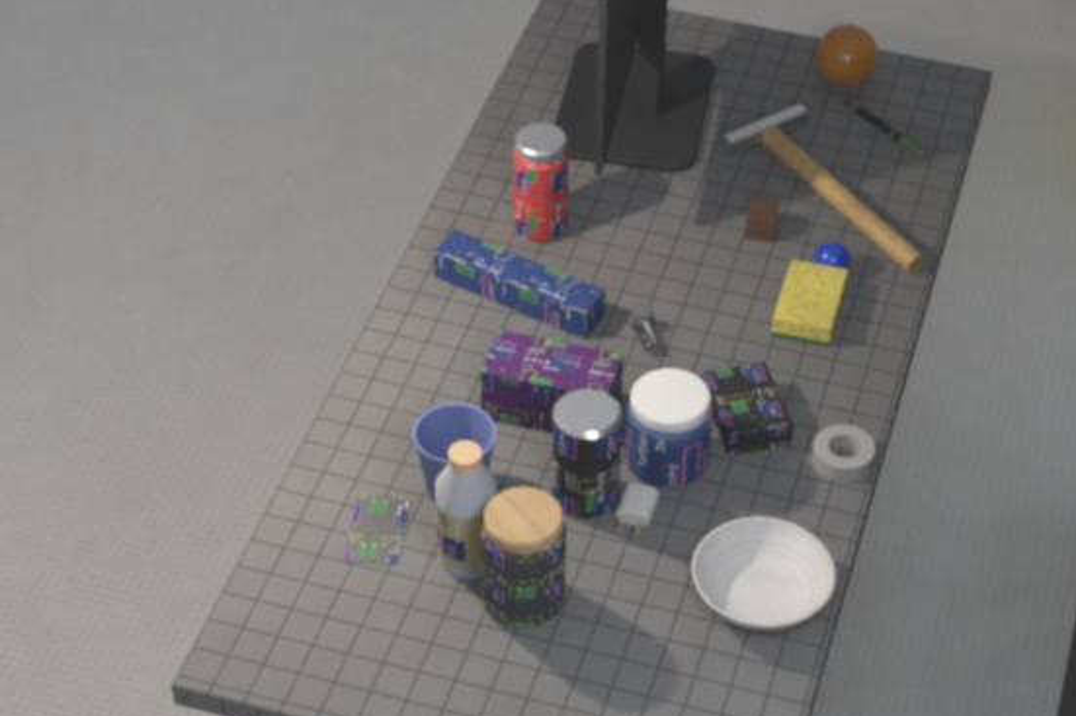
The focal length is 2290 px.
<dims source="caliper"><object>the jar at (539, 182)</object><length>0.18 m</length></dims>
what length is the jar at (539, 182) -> 0.18 m.
